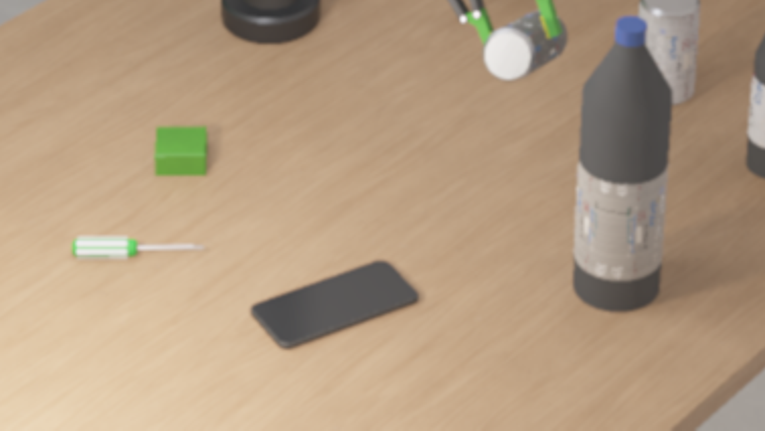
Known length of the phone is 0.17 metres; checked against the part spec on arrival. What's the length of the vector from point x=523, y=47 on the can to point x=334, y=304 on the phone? 0.35 metres
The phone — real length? 0.17 metres
